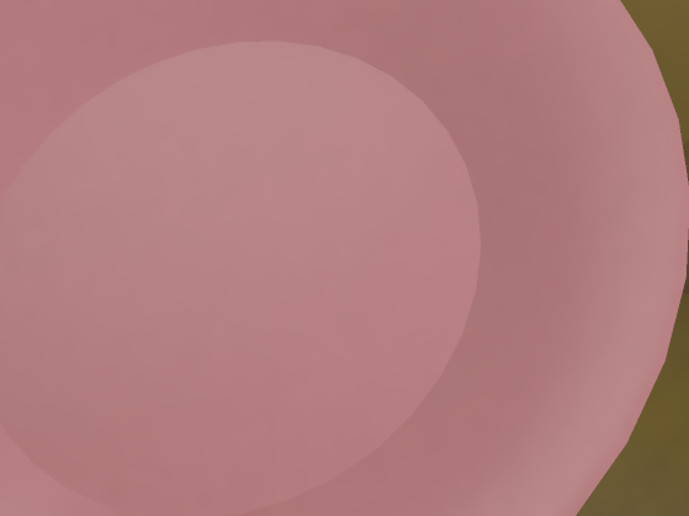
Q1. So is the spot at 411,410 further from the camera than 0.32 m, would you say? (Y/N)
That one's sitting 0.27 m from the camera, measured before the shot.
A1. N

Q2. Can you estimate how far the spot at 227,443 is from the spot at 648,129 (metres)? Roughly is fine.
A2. approx. 0.09 m

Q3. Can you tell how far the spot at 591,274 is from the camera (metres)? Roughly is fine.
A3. approx. 0.27 m

